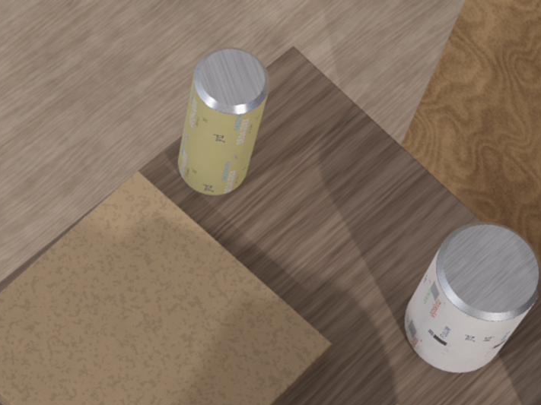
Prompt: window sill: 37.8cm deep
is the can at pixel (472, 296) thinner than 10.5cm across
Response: yes

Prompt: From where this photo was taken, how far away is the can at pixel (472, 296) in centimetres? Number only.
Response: 110.8

